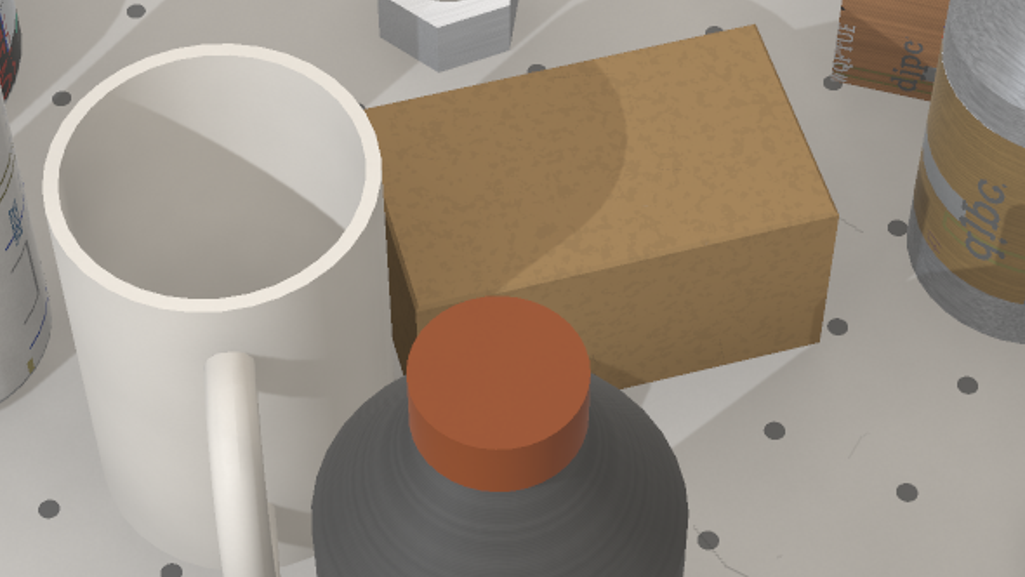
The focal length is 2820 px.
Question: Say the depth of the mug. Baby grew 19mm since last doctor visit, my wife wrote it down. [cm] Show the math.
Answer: Real span ≈ 6.4 cm
Opposite edges: (80, 369), (389, 300)
Span in the image = √((389 - 80)² + (369 - 300)²) = 317 px
Depth = focal length · real span / span in the image = 2820 · 6.4 / 317 = 56.9 cm
